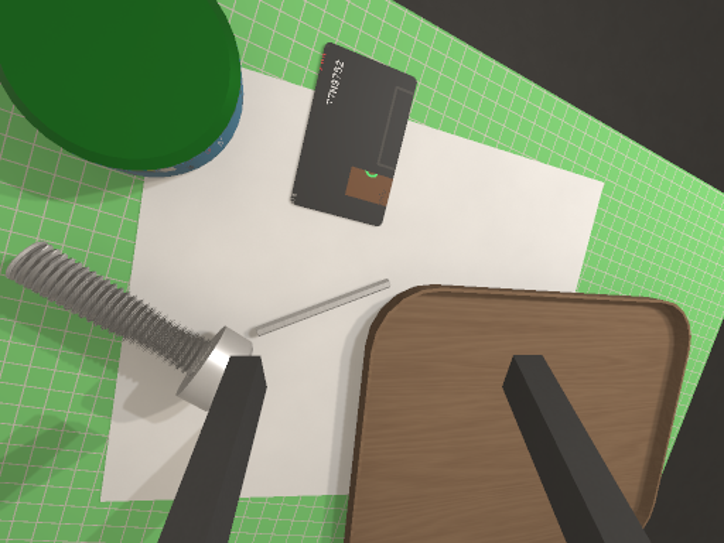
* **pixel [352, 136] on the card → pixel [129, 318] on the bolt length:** 14.1 centimetres.
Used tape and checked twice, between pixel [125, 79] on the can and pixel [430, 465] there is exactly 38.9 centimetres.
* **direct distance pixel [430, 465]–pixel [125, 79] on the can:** 38.9 centimetres.
